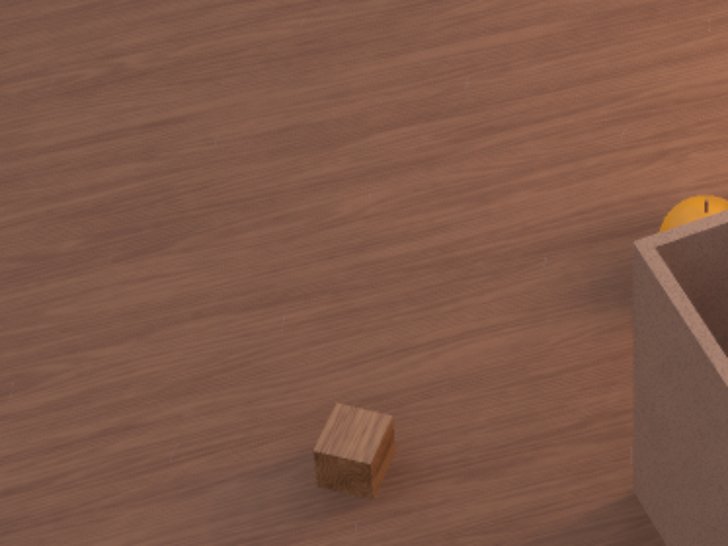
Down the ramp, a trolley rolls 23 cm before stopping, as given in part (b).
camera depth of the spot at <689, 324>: 185 cm.
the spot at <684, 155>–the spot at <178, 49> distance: 36 cm.
